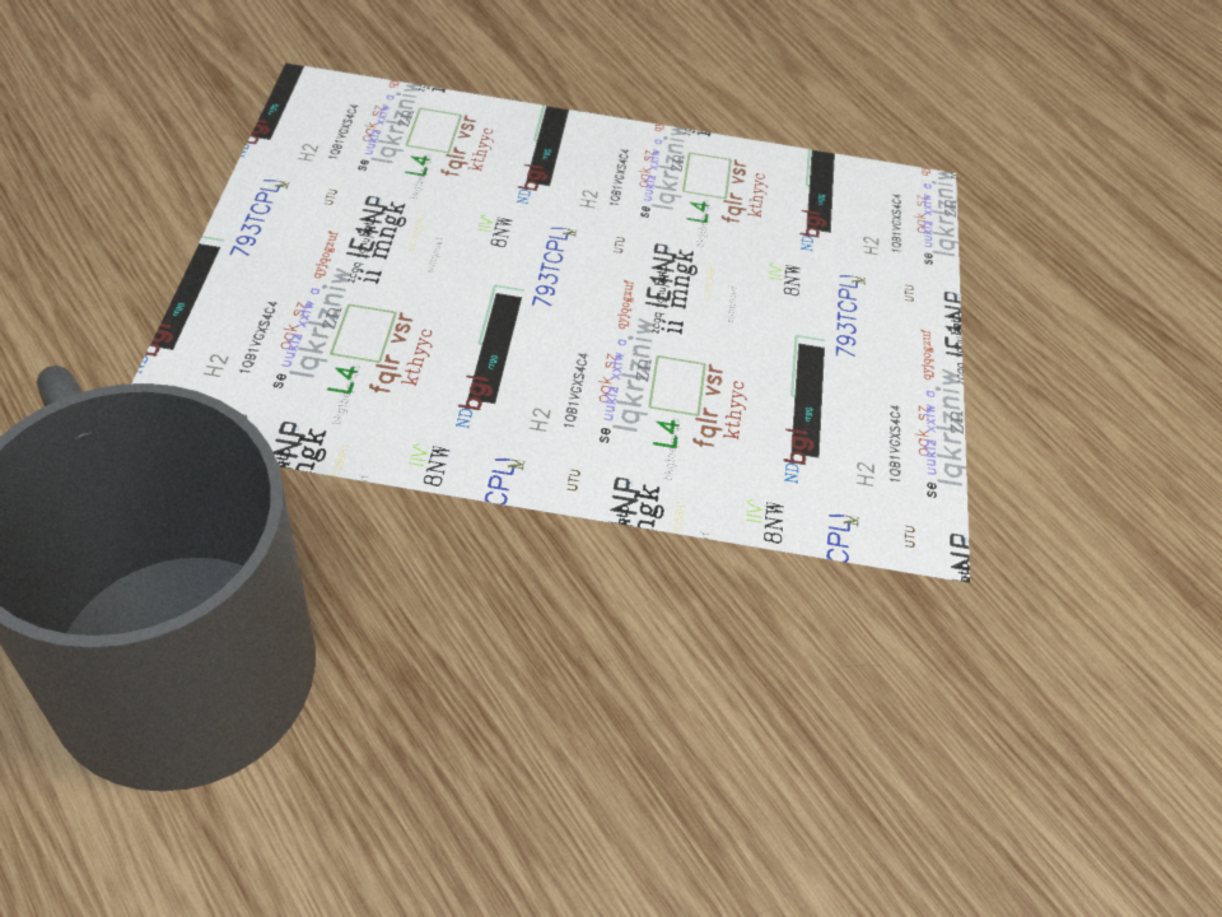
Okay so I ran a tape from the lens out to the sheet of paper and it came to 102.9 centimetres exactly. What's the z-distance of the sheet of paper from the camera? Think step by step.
Distance = 102.9 cm (from the question)
No estimate is needed, so the answer is 102.9 cm.
